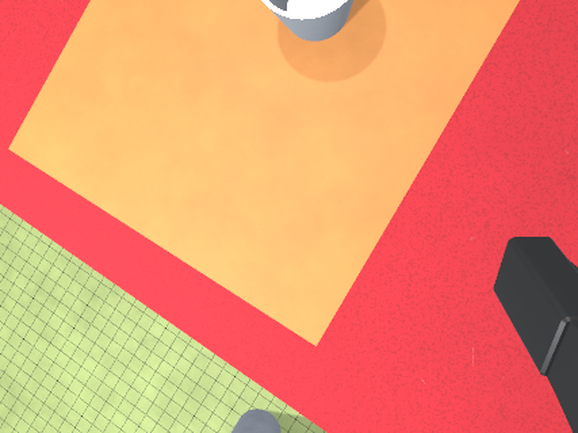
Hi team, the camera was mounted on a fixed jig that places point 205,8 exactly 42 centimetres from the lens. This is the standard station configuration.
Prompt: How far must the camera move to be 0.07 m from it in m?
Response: 0.35 m

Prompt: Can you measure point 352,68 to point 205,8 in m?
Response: approx. 0.128 m

